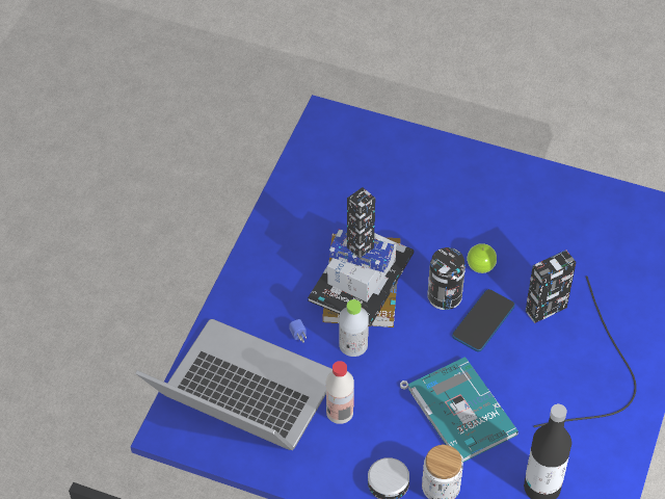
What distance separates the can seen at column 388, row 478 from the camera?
I'd estimate 10.3 ft.
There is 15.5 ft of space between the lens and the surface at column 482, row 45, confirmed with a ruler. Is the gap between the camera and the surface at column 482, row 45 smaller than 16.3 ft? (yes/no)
yes
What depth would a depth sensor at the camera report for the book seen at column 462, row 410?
9.8 ft.
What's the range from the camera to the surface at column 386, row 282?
The depth is 10.3 ft.
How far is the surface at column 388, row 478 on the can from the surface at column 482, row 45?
I get 7.1 ft.
